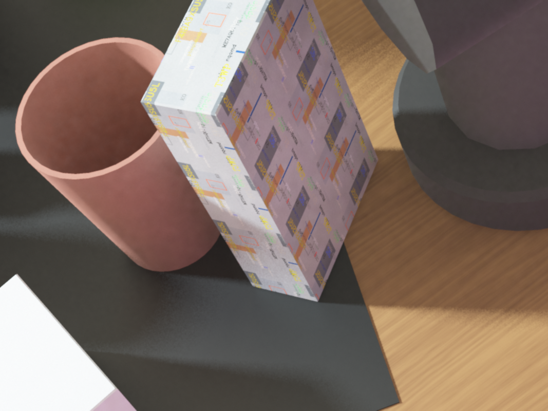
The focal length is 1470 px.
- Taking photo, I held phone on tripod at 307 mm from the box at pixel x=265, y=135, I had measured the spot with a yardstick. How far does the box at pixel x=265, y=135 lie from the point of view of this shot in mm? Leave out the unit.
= 307
